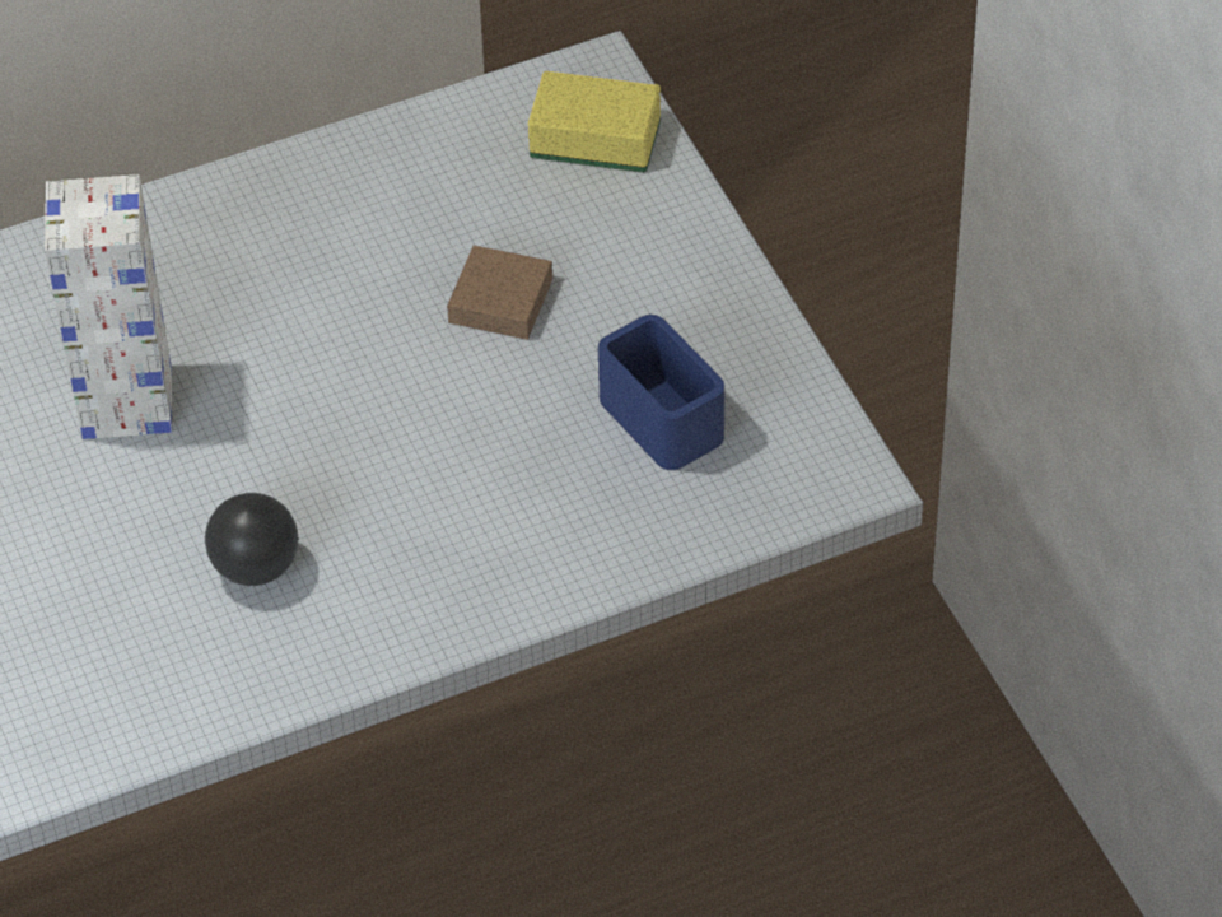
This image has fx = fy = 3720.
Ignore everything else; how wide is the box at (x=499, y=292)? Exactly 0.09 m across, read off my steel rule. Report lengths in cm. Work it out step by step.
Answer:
Real size = 9.0 cm (as stated)
So the width is 9.0 cm.
